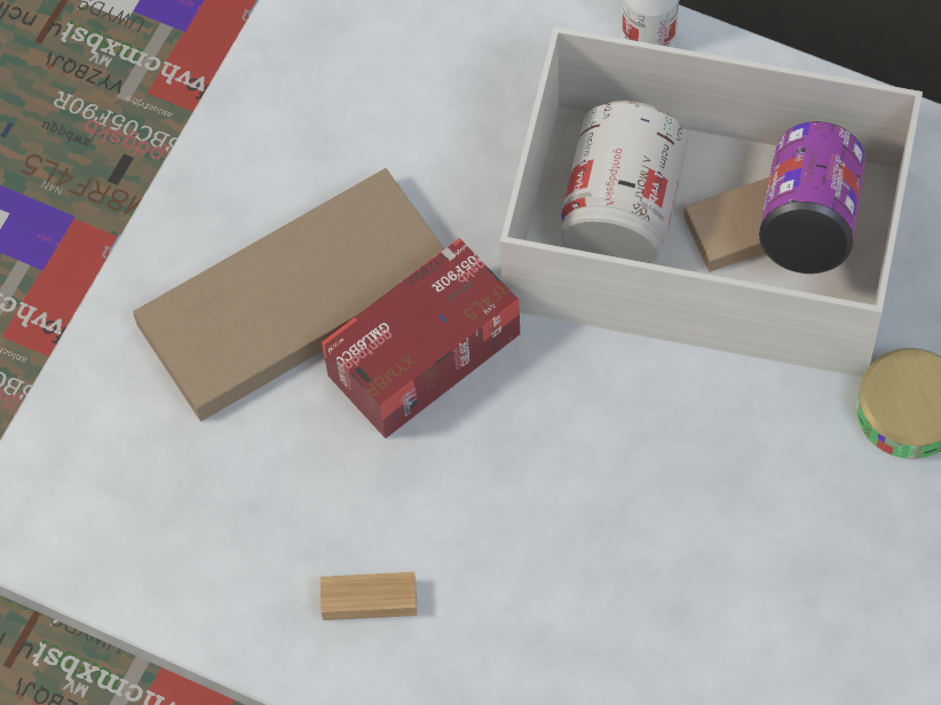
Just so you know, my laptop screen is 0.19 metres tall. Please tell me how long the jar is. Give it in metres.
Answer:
0.12 metres
